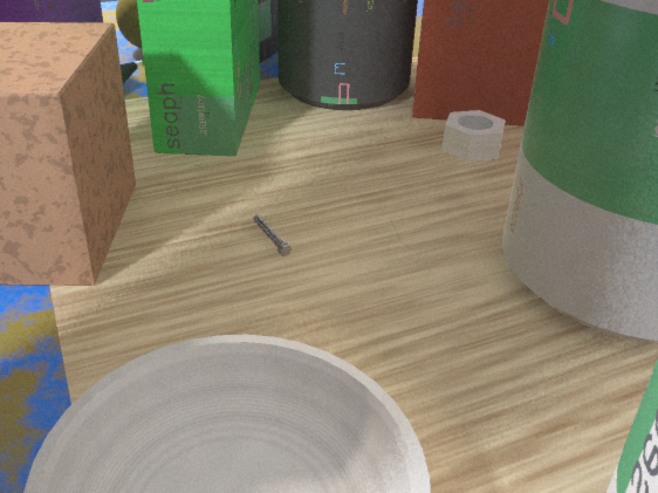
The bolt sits 26 cm from the camera.
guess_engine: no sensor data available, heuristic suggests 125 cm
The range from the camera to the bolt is 26 cm.
